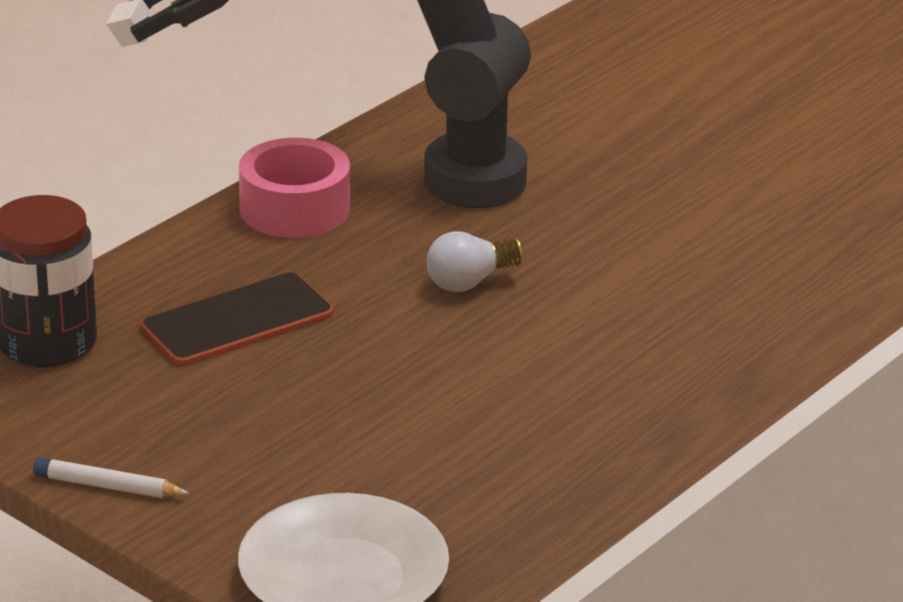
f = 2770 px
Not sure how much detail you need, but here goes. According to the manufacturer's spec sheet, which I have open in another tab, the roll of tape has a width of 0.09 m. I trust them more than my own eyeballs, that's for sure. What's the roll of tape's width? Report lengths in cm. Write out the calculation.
Real span = 9.0 cm (given)
So the width is 9.0 cm.
